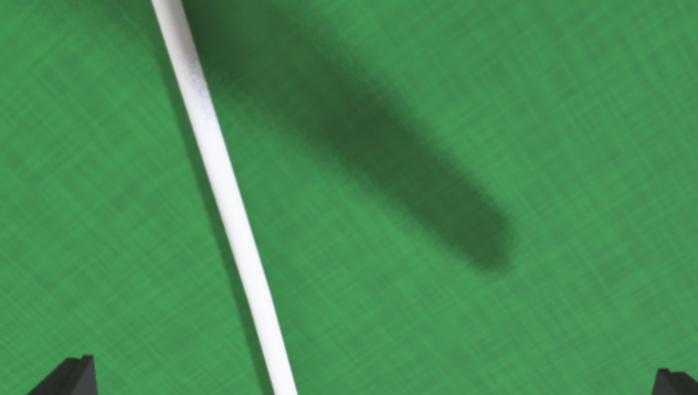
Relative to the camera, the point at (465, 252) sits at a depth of 12.3 cm.
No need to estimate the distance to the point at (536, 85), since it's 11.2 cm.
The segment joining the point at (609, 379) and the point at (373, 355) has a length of 4.8 cm.
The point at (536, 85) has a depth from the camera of 11.2 cm.
